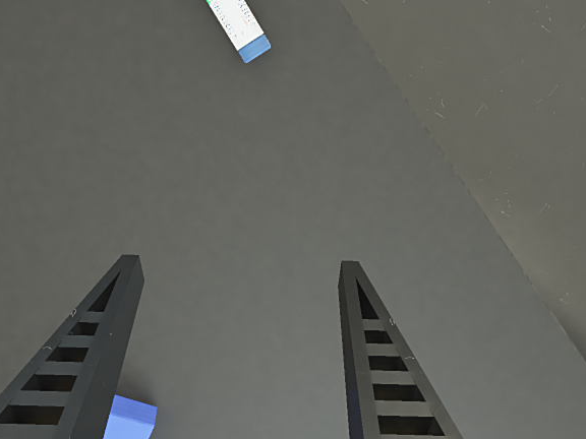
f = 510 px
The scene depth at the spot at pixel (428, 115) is 119 cm.
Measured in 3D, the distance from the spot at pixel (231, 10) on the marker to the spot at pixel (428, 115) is 99 cm.
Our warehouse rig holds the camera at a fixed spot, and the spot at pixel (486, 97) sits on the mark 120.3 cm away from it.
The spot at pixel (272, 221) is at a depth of 32.3 cm.
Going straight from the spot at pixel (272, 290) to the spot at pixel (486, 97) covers 104.1 cm.
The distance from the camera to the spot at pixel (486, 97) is 120.3 cm.
